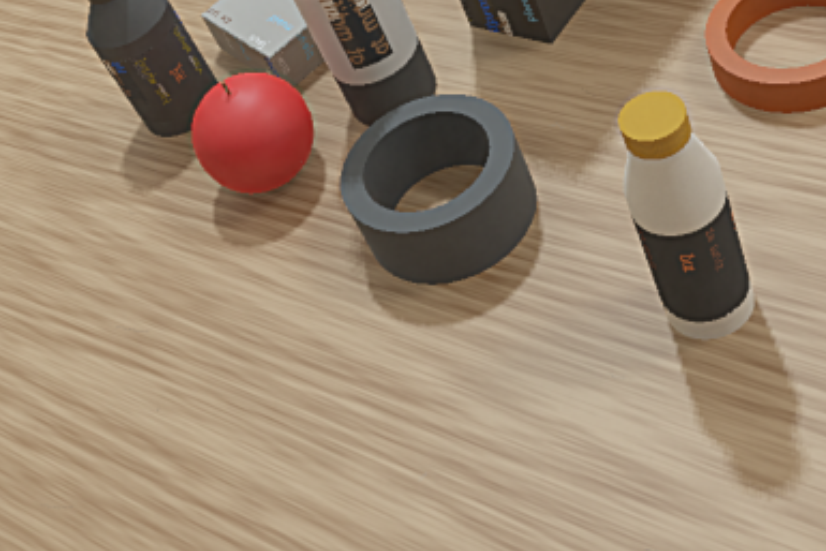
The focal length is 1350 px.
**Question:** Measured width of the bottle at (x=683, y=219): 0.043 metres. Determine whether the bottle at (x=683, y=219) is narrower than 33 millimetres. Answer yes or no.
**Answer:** no

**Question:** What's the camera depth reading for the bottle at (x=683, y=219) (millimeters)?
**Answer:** ~616 millimetres

